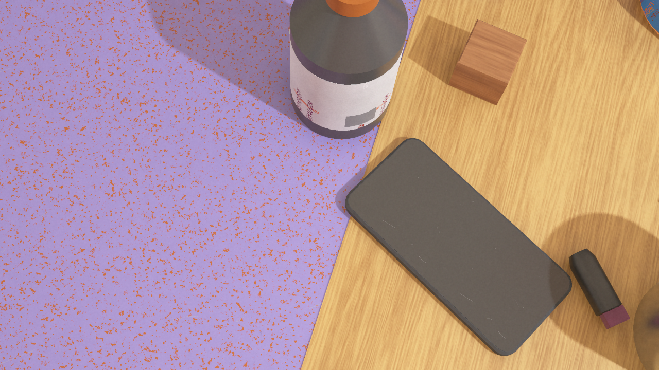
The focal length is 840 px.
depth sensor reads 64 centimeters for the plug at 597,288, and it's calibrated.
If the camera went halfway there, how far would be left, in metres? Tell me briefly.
Going by the figure you gave, it's 0.32 m.
